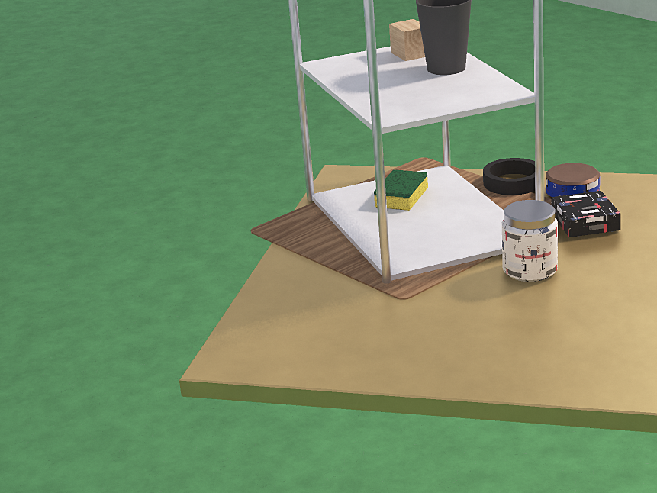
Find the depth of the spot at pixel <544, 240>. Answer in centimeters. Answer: around 179 cm
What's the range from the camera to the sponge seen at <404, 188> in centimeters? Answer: around 205 cm
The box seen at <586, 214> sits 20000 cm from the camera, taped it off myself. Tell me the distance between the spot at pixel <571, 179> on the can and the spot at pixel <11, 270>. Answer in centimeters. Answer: around 223 cm
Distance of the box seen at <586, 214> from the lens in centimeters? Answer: It looks closer to 194 cm, so I'd double-check that 20000 cm.
